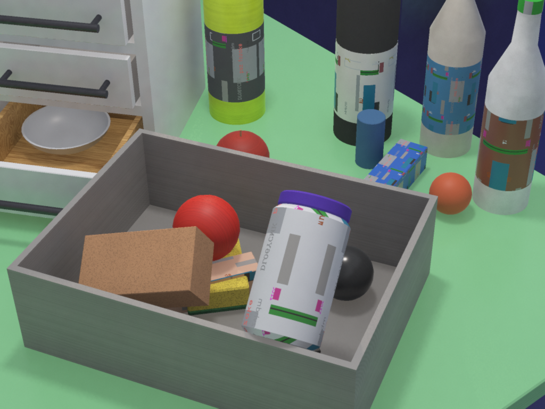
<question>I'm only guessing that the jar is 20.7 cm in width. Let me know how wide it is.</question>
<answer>8.2 cm</answer>
